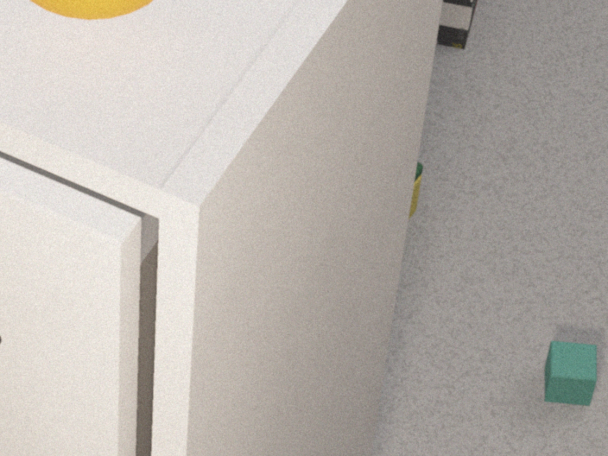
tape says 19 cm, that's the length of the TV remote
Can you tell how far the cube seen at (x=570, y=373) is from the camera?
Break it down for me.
Actual size: about 2.5 cm
Edge pixels: (545, 370), (596, 375)
Size in the image = sqrt((596 - 545)^2 + (375 - 370)^2) = 51 px
Focal length: about 2420 px
Depth = focal length * actual size / size in the image = 2420 * 2.5 / 51 = 118.6 cm
